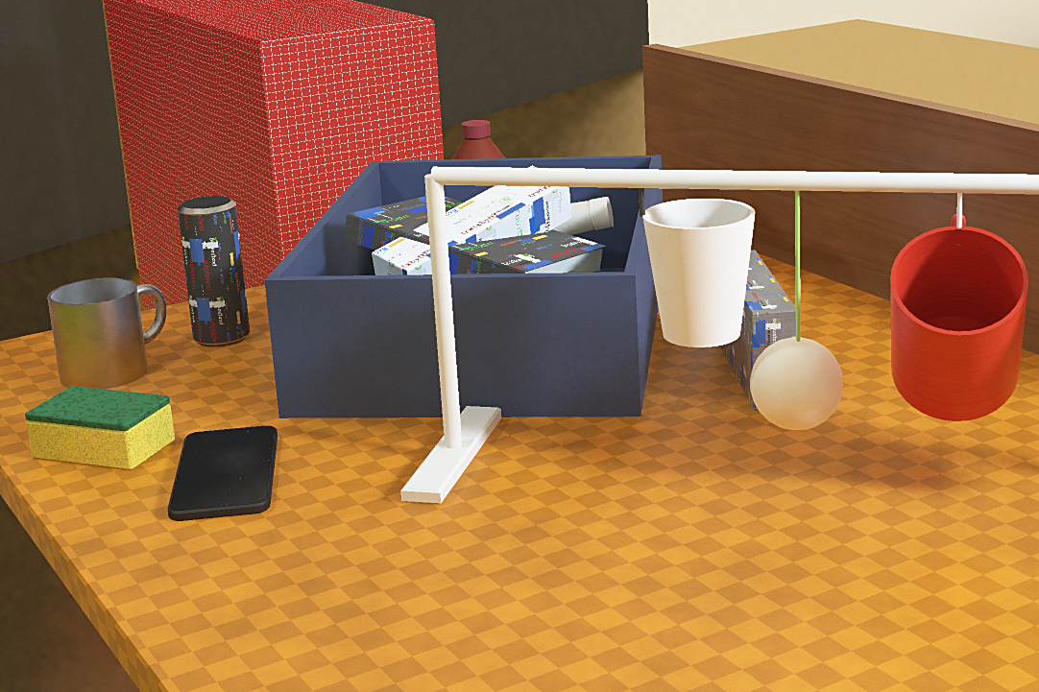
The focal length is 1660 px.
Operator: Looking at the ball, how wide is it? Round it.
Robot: About 6 centimetres.
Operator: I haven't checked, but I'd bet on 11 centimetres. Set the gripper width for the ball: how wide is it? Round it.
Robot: 6 centimetres
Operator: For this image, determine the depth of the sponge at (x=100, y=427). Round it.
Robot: It's roughly 128 centimetres from the lens.
